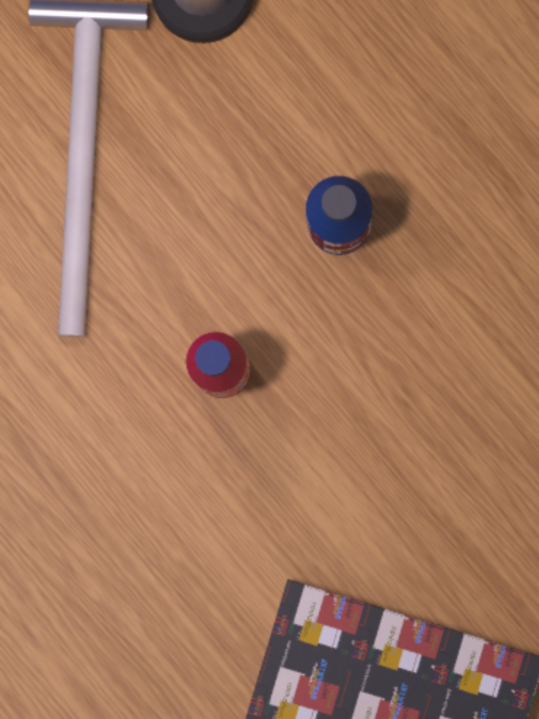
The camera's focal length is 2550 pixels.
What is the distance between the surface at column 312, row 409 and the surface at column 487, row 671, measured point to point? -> It comes to 0.29 m.
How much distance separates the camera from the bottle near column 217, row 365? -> Roughly 2.21 m from the viewpoint.
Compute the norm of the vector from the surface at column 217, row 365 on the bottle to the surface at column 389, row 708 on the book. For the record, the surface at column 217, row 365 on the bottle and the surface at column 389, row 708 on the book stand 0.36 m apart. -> No need to estimate: it's 0.36 m.
